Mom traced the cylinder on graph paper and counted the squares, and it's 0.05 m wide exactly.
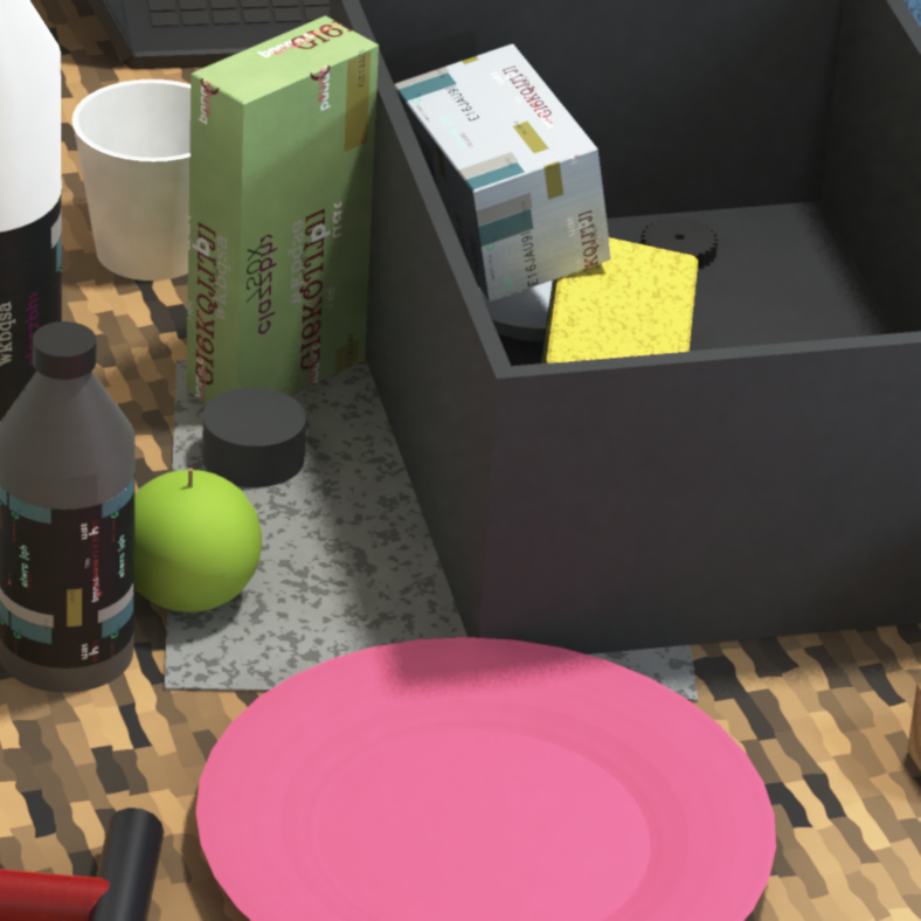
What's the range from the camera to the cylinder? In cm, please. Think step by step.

True size = 5.0 cm (as stated)
Opposite edges: (202, 437), (304, 437)
Size in the image = 304 - 202 = 102 px
Focal length ≈ 4230 px
Depth = focal length * true size / size in the image = 4230 * 5.0 / 102 = 207.4 cm
